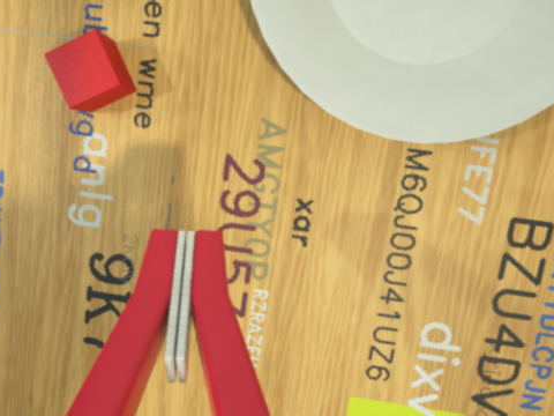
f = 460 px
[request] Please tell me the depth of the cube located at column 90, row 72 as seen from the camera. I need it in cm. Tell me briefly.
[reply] Roughly 17.9 cm.
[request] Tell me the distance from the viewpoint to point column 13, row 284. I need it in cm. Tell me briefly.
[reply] About 21.6 cm.
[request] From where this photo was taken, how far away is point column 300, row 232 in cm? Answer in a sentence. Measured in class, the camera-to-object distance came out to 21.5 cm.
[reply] The stated value is 21.5 cm.
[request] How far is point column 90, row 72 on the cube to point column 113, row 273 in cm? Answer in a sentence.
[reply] It comes to 9.4 cm.
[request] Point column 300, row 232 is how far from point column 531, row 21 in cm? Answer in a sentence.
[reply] I get 13 cm.
